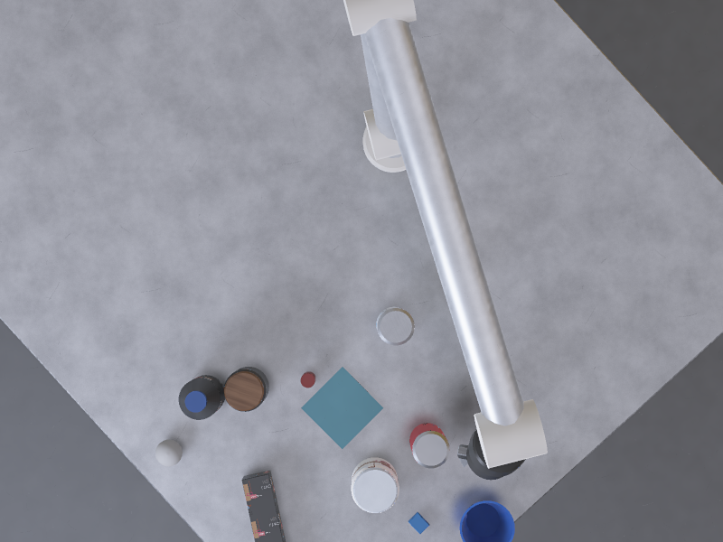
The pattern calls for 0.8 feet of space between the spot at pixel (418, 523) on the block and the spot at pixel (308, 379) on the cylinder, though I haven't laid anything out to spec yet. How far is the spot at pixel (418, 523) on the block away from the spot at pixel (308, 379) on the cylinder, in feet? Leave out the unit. 0.9
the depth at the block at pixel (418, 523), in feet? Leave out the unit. 7.5
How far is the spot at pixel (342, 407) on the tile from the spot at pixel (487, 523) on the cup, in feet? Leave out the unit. 0.9
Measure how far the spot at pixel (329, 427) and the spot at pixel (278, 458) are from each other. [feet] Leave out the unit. 0.3
